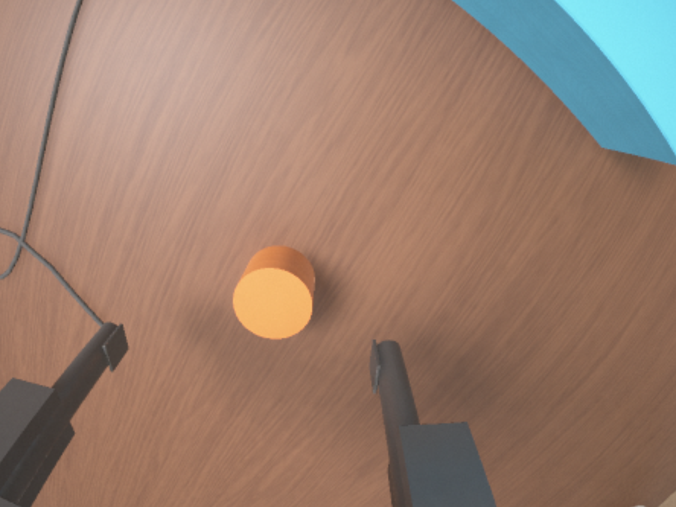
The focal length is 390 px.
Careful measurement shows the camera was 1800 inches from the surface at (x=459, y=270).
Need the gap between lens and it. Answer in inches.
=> That 1800 inches doesn't fit this picture. I'd estimate 7.1 inches.
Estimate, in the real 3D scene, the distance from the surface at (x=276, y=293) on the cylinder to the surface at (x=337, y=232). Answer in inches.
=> ~1.6 inches
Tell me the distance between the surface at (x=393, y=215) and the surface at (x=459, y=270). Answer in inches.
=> ~1.7 inches
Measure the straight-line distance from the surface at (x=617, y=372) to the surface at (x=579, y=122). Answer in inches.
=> ~6.6 inches
